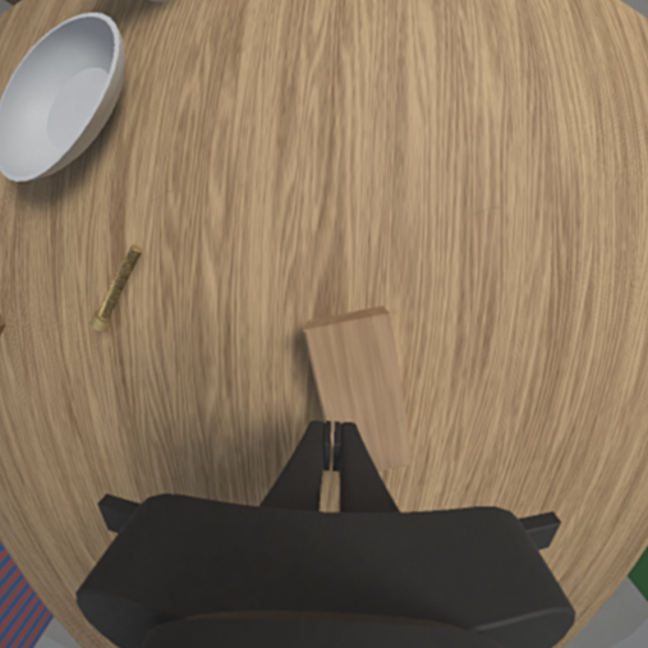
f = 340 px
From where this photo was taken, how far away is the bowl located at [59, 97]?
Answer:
It's 144 millimetres away.
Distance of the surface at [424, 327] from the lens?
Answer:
171 millimetres or so.
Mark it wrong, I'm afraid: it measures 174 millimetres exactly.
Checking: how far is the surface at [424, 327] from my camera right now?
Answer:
Depth: 174 millimetres.
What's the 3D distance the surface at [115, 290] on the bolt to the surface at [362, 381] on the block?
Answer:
I get 143 millimetres.
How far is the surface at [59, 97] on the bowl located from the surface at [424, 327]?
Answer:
It comes to 288 millimetres.
